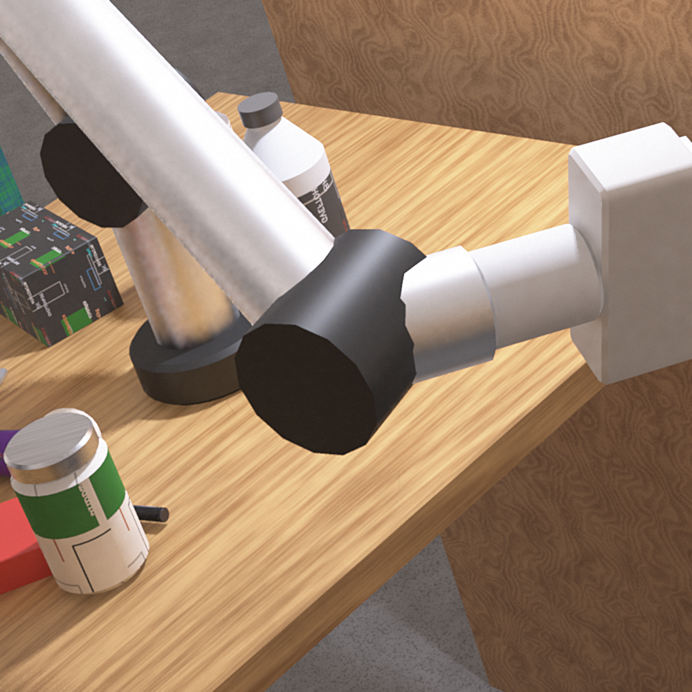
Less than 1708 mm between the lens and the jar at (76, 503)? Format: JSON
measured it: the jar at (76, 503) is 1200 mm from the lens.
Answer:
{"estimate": true}
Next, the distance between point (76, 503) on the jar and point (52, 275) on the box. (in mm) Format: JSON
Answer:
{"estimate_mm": 369}
